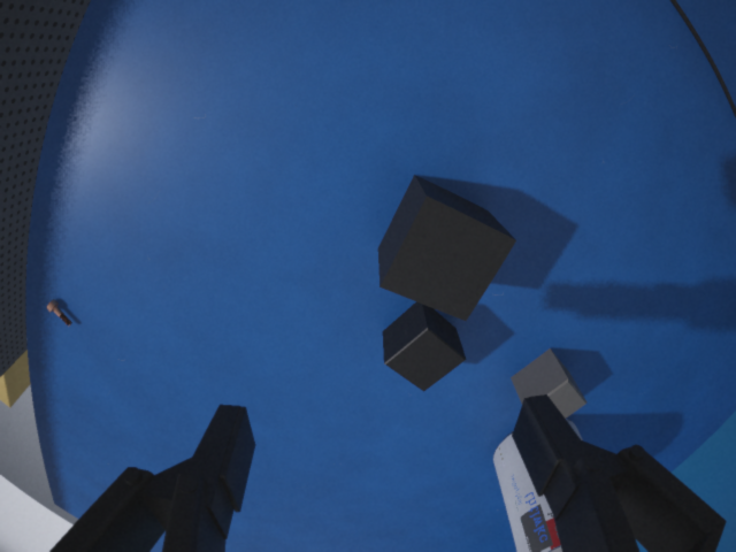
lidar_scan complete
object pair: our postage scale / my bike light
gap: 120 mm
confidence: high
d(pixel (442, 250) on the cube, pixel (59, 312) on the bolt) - 264 mm
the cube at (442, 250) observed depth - 149 mm
